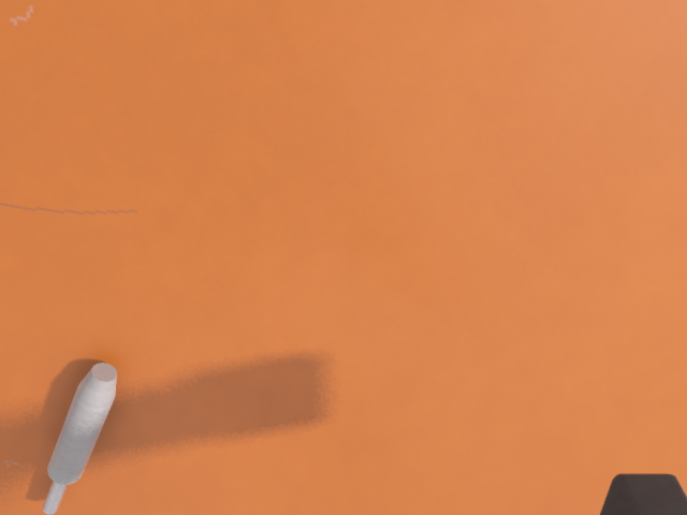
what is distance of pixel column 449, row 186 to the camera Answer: About 12.4 centimeters from the camera.
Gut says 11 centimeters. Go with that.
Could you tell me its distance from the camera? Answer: Around 12.4 centimeters.
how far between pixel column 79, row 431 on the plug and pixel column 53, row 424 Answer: Roughly 1.6 centimeters in a straight line.
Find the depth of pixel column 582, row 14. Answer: Roughly 10.7 centimeters.
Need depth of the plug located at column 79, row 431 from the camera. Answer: The depth is 14.7 centimeters.
